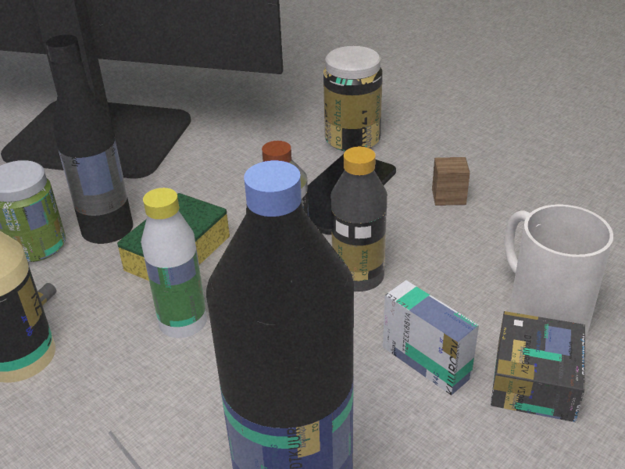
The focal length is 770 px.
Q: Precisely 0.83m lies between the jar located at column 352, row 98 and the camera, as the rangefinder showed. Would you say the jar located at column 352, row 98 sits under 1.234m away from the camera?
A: Yes
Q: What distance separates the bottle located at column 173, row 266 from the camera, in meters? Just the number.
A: 0.603
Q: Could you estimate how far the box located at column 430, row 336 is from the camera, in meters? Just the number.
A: 0.58
